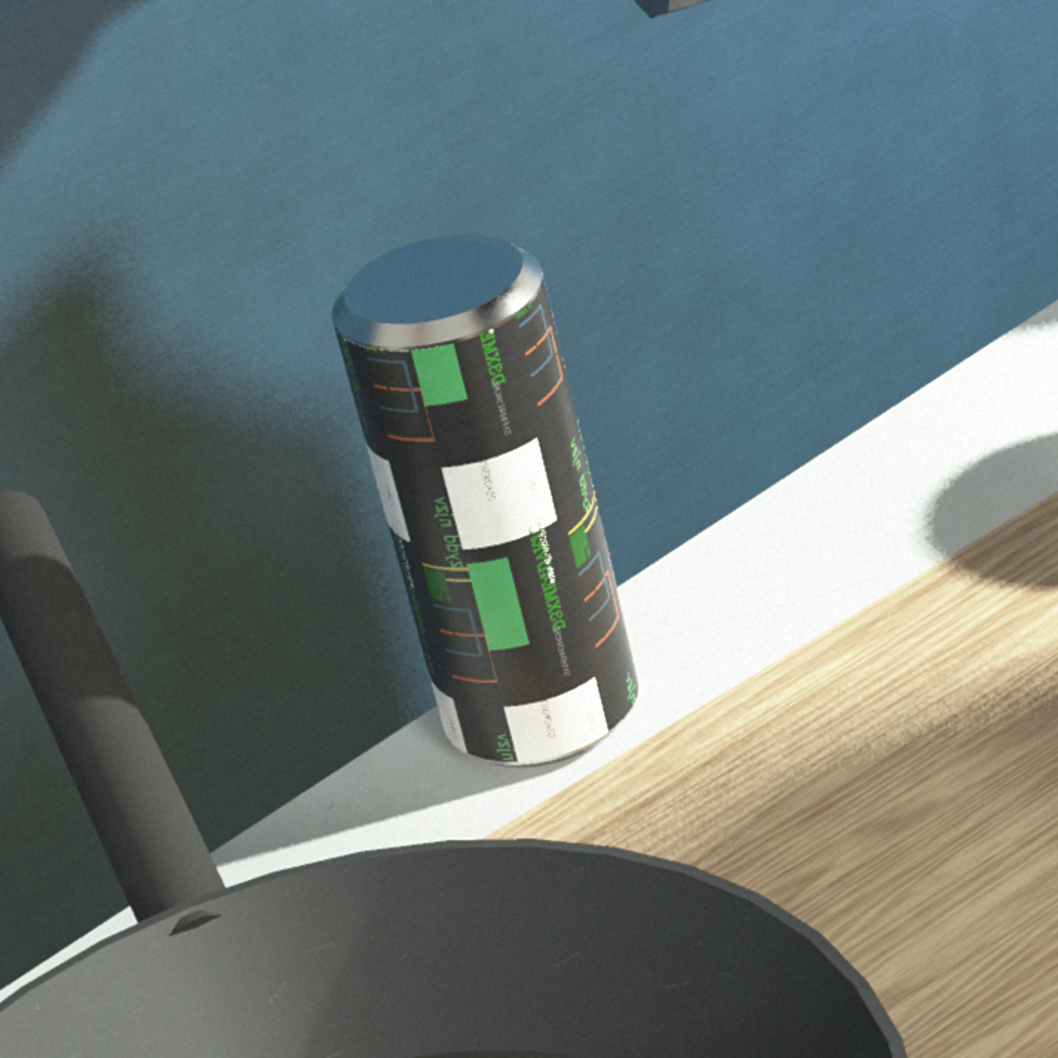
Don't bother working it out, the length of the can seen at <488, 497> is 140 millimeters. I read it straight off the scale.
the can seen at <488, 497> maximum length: 140 millimeters
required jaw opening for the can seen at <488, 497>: 52 millimeters
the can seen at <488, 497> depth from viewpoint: 837 millimeters
